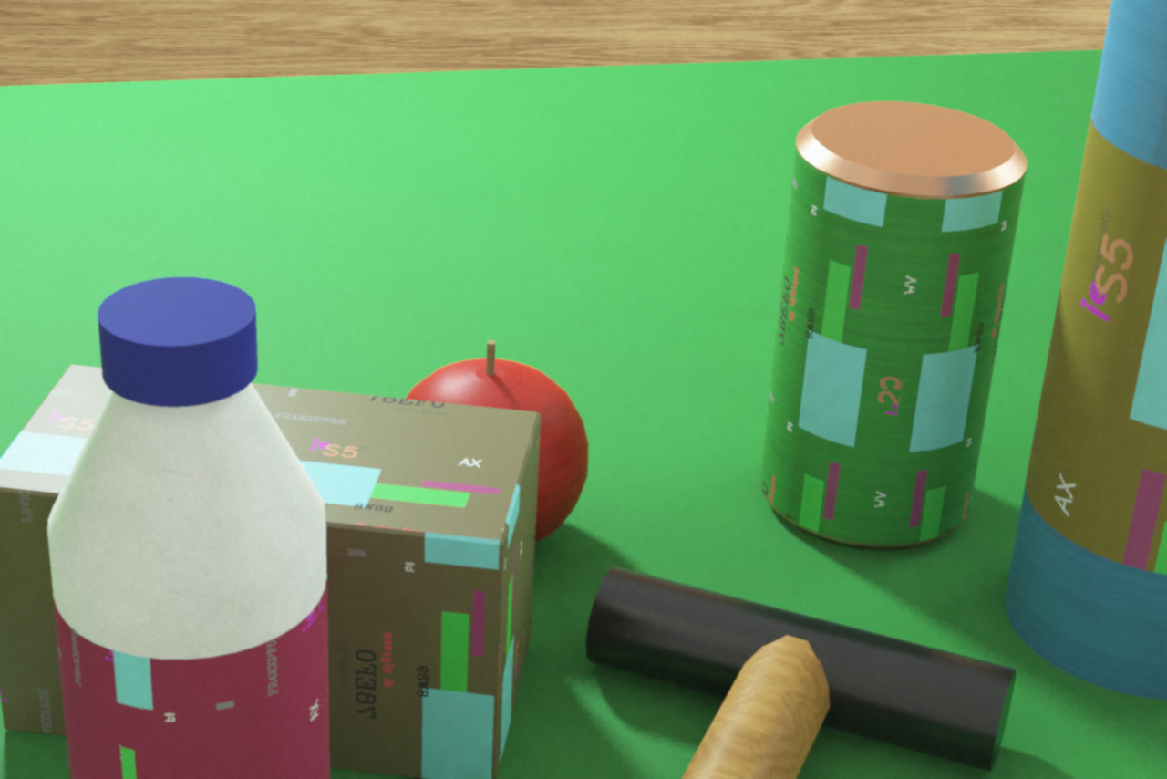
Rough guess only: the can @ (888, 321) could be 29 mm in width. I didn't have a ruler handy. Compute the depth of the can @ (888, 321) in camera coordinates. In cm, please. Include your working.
Real span ≈ 6.4 cm
Edges: (778, 308), (997, 343)
Span in pixels = √((997 - 778)² + (343 - 308)²) = 222 px
Focal length ≈ 2020 px
Depth = focal length × real span / span in pixels = 2020 × 6.4 / 222 = 58.2 cm
